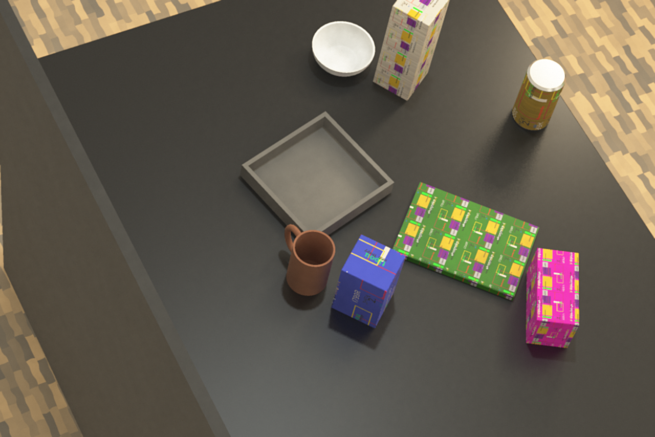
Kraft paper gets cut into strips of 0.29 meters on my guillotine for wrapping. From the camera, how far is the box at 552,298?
approx. 2.89 meters

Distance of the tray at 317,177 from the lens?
approx. 3.04 meters

